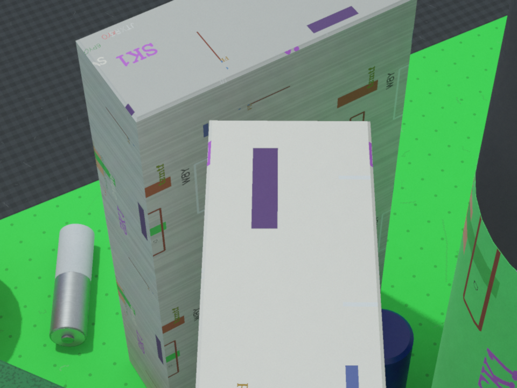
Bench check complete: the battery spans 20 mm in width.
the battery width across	20 mm.
